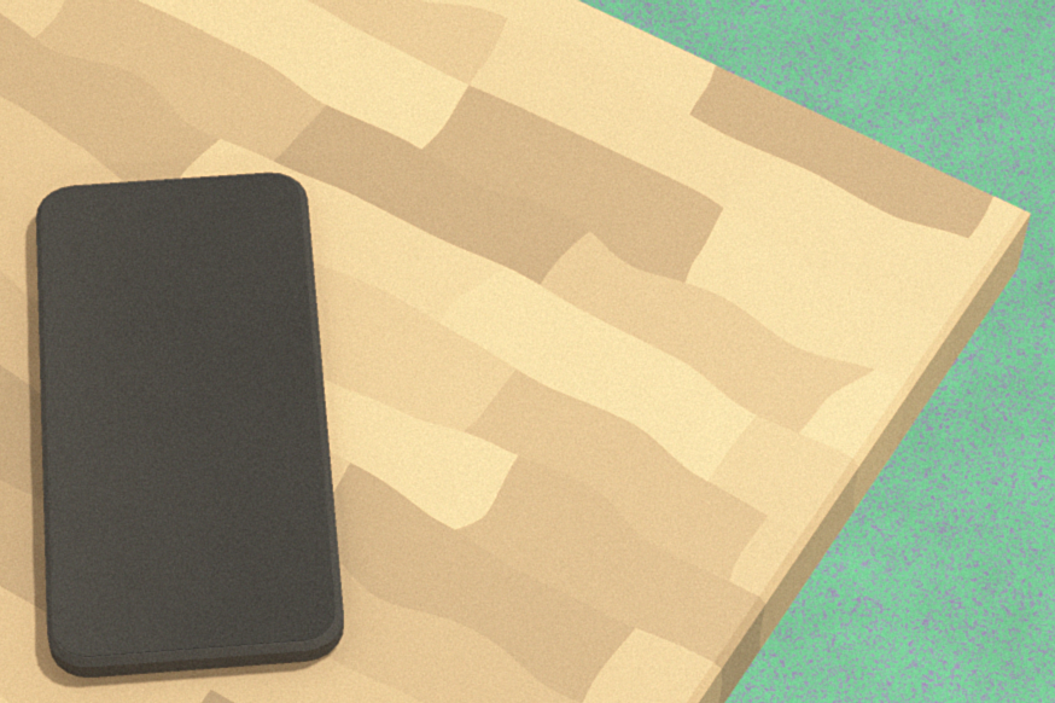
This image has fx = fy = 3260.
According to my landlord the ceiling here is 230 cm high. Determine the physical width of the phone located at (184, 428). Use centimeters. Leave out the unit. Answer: 7
